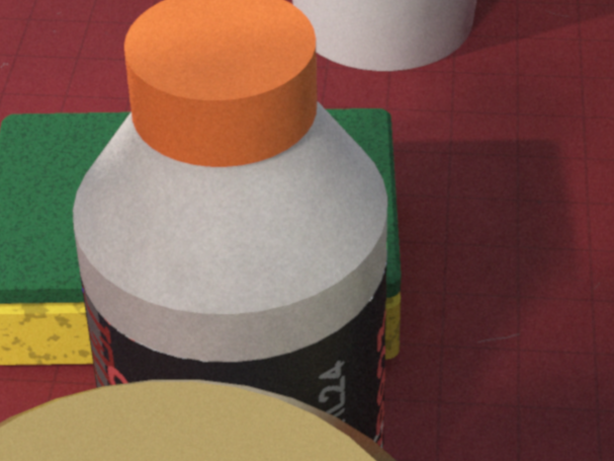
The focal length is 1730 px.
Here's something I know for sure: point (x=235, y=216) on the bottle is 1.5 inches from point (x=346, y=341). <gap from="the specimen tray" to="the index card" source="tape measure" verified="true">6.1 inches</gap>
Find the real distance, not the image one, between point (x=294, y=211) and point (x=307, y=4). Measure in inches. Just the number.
8.1
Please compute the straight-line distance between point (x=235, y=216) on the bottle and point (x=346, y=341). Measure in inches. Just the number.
1.5
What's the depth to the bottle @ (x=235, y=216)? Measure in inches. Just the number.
12.3
